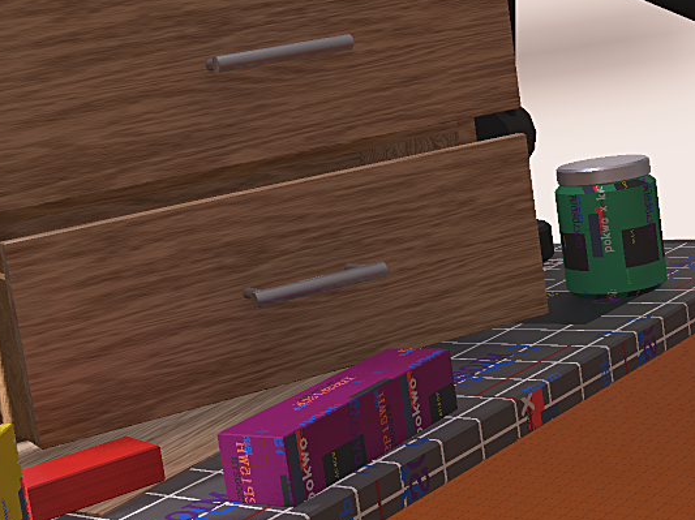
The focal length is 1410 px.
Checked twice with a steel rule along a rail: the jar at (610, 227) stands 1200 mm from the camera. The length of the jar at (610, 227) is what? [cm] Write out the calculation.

Distance from the camera = 120.0 cm (from the question)
Edges: (602, 158), (618, 298)
Size in pixels = √((618 - 602)² + (298 - 158)²) = 141 px
Real size = distance from the camera · size in pixels / focal length = 120.0 · 141 / 1410 = 12.0 cm
